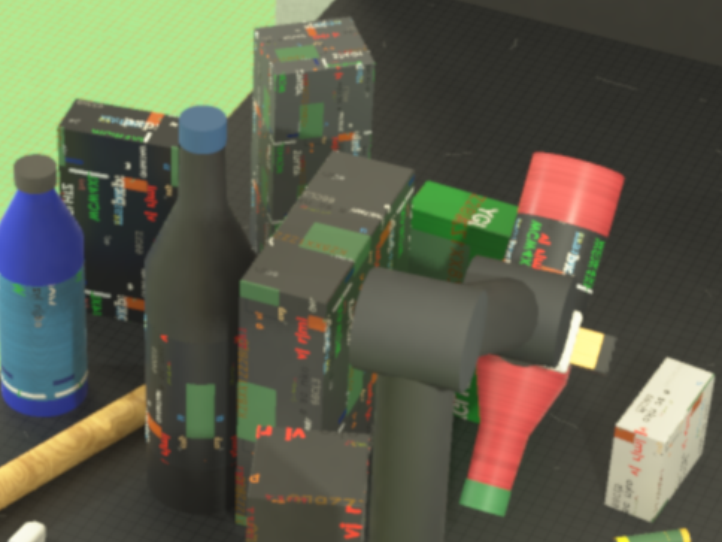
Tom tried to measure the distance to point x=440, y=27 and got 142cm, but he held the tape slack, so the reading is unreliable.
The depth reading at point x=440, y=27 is 228cm.
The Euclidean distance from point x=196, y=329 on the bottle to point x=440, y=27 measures 70cm.
